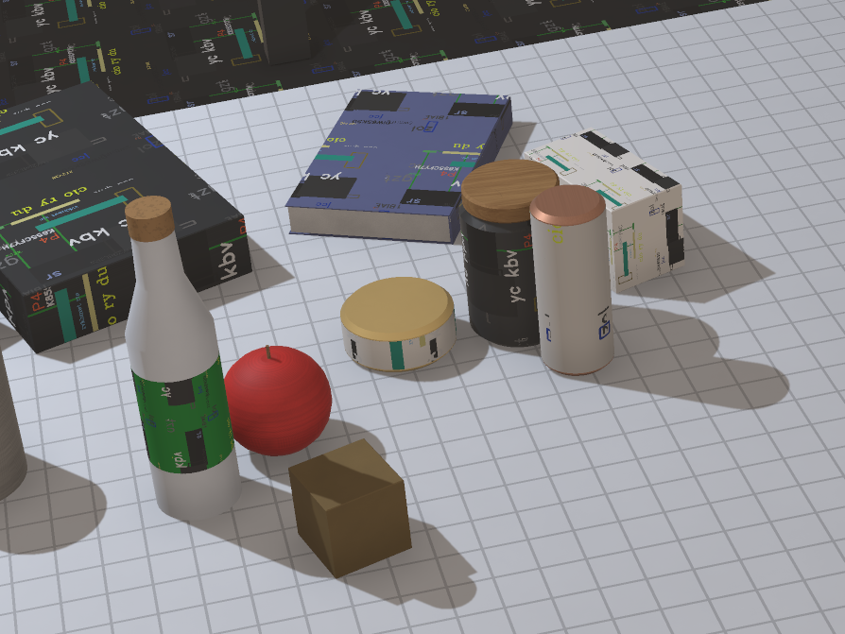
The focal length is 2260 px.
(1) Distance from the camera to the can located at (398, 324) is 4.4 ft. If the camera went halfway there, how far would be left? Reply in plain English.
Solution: It works out to 2.2 ft.
